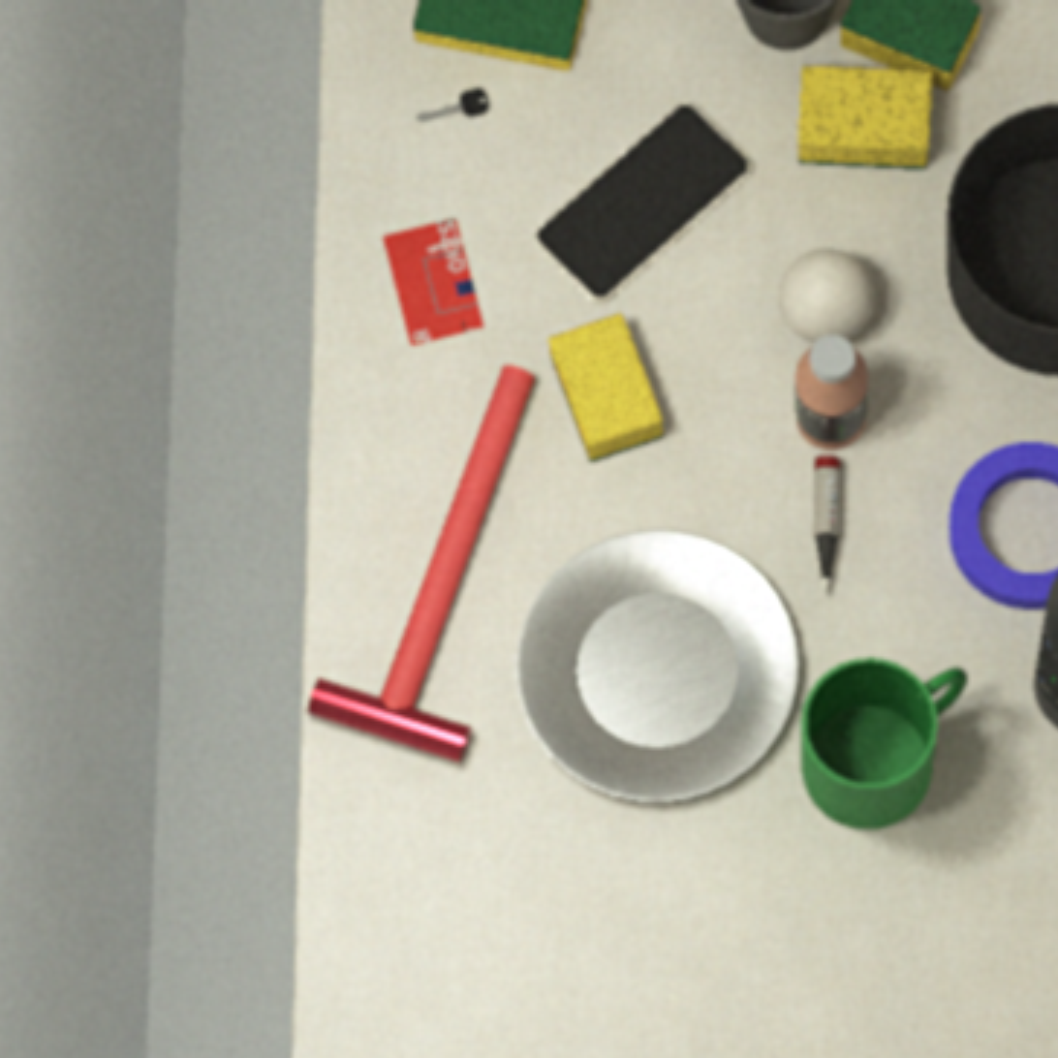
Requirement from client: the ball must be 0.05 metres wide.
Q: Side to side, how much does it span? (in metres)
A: Approx. 0.06 metres
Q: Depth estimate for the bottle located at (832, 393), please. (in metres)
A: Approx. 3.22 metres
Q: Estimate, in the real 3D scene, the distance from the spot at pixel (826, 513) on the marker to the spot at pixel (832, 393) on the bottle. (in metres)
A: Approx. 0.1 metres
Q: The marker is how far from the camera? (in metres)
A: Approx. 3.28 metres
